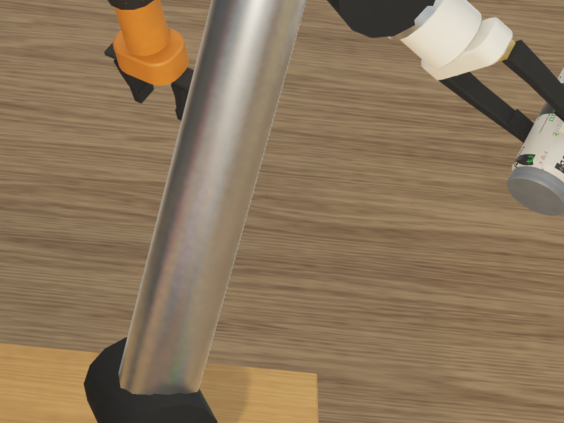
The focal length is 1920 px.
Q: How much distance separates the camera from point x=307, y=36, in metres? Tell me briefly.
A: 4.42 m or so.
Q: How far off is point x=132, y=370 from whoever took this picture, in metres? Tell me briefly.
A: Point x=132, y=370 sits about 1.82 m away.
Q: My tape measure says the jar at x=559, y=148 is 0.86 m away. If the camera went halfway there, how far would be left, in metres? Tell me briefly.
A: It works out to 0.43 m.
